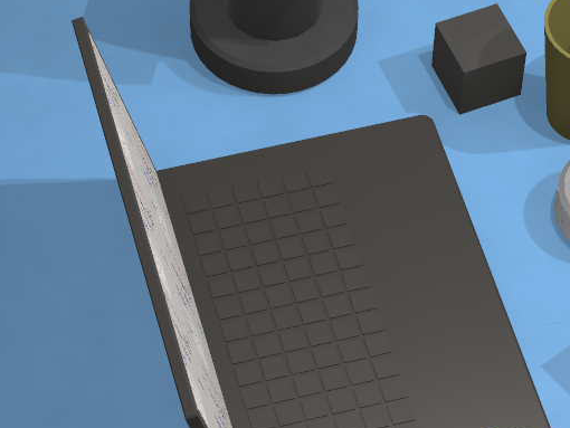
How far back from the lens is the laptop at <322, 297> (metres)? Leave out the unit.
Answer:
1.78
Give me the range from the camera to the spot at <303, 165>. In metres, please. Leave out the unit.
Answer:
1.85
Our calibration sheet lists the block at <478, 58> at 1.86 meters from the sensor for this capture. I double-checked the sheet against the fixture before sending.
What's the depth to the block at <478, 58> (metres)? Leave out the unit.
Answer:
1.86
